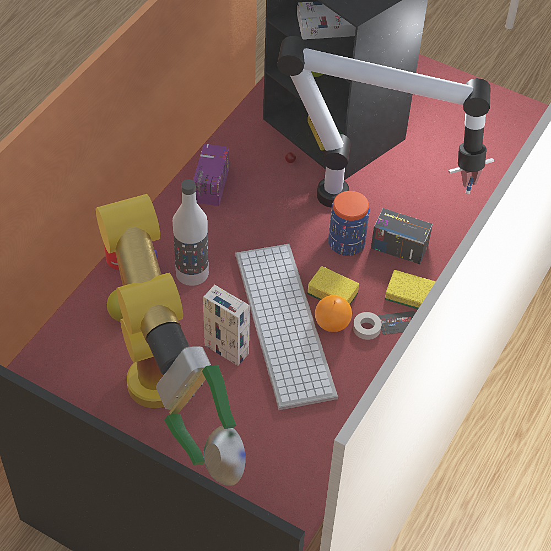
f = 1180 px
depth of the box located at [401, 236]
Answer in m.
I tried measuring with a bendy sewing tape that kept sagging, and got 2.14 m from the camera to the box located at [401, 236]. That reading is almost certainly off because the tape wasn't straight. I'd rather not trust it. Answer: approximately 2.72 m
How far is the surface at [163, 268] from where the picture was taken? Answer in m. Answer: approximately 2.74 m
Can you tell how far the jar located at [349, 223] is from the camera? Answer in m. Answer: approximately 2.68 m
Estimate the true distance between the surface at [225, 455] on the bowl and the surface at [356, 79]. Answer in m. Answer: approximately 0.97 m
